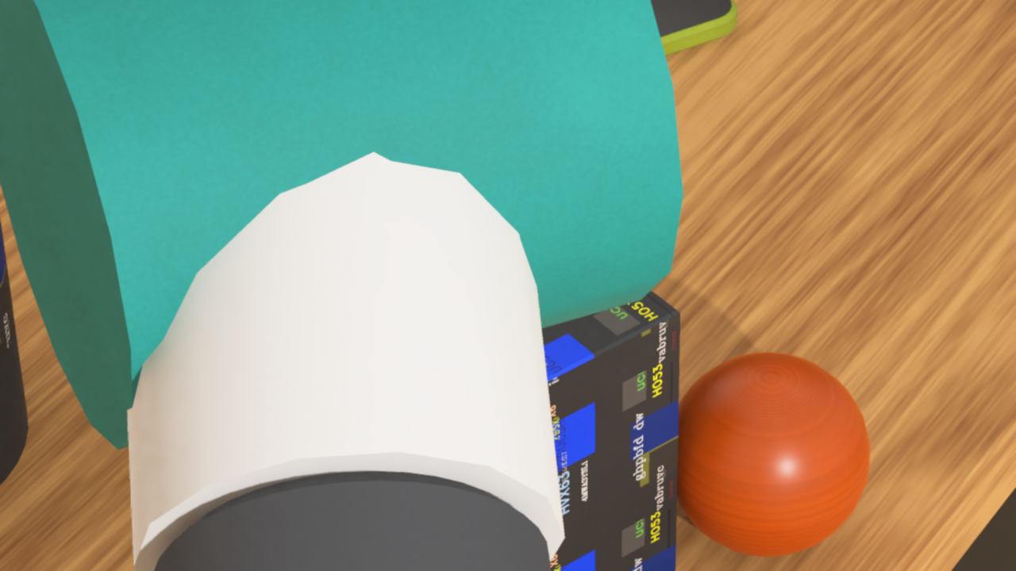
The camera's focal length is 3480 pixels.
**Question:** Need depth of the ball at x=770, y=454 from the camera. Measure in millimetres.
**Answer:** 940 mm

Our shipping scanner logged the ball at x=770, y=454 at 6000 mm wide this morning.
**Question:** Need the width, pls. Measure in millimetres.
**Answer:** 6000 mm can't be right. It looks like about 53 mm.

